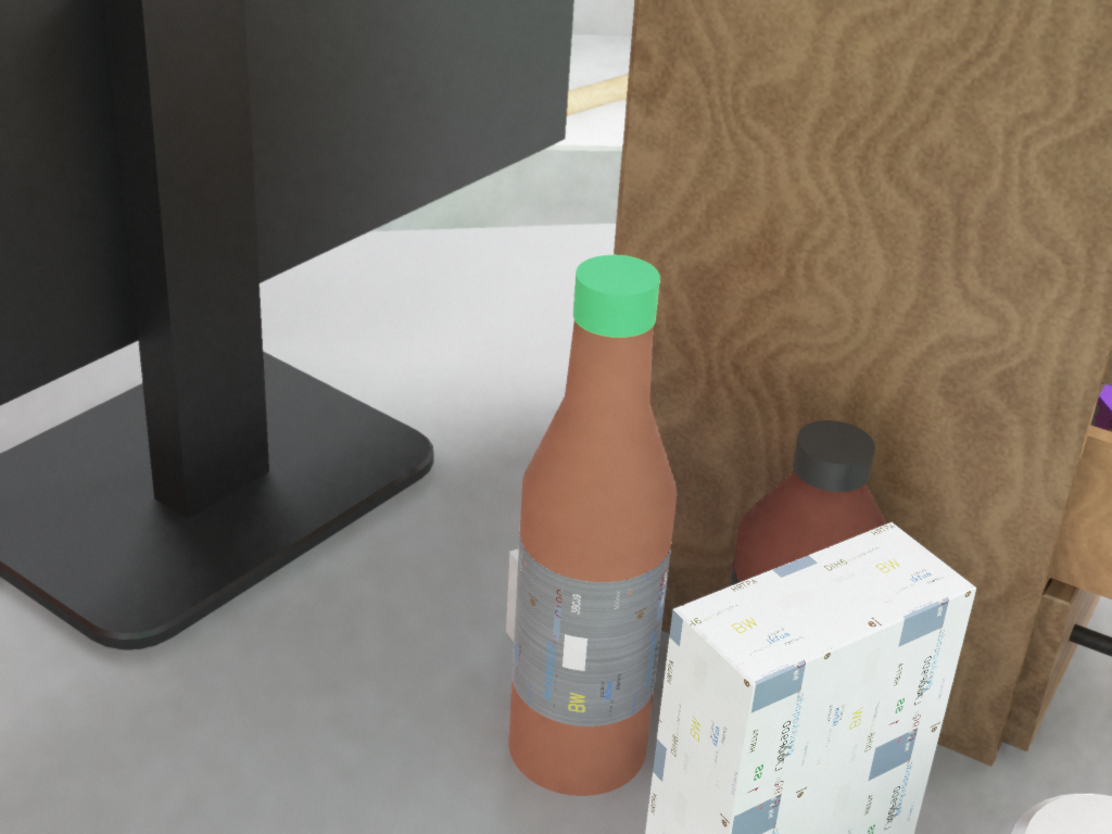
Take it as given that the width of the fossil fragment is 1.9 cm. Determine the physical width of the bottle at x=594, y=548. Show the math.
Distance from the camera: about 62.2 cm
Edges: (520, 520), (673, 530)
Span in the image = sqrt((673 - 520)^2 + (530 - 520)^2) = 153 px
Focal length: about 1620 px
Physical span = distance from the camera * span in the image / focal length = 62.2 * 153 / 1620 = 5.9 cm
